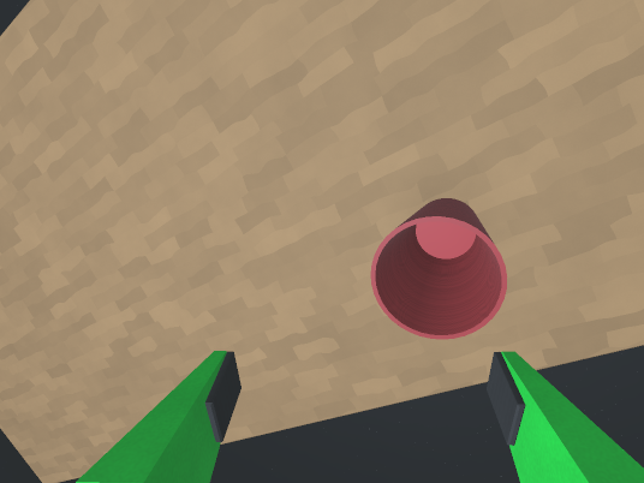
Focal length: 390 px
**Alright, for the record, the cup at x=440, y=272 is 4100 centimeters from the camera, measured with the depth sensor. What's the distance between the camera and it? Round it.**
I think there's been a mix-up: it looks like 31 centimeters, not 4100 centimeters.

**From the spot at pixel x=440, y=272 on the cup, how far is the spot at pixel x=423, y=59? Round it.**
17 centimeters or so.

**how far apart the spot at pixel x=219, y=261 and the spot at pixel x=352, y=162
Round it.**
The distance is about 18 centimeters.

